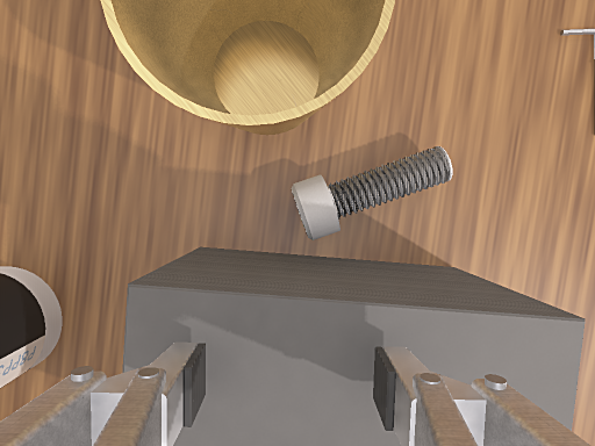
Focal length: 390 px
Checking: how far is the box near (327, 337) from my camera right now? It's about 12 cm away.
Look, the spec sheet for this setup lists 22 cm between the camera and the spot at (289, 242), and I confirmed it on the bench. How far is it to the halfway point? Going by the figure you gave, it's 11 cm.
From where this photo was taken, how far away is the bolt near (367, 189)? It's 19.6 cm away.
